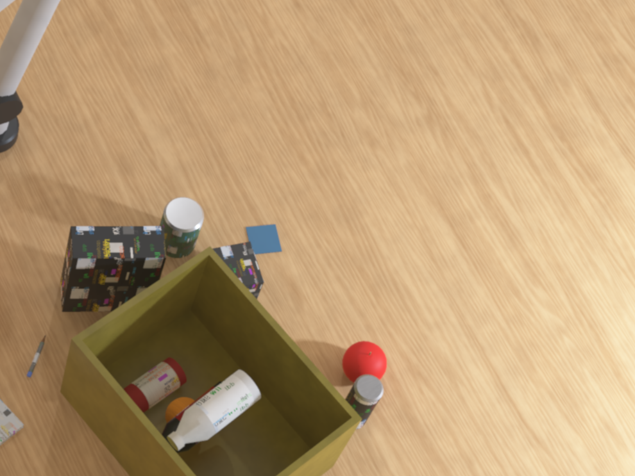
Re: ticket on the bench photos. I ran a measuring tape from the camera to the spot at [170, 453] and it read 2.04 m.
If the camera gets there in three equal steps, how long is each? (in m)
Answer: 0.68 m.
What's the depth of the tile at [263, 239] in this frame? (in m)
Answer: 2.39 m.
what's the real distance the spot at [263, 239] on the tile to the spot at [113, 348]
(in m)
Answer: 0.3 m.
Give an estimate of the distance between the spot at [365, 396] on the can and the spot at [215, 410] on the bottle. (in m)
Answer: 0.21 m.
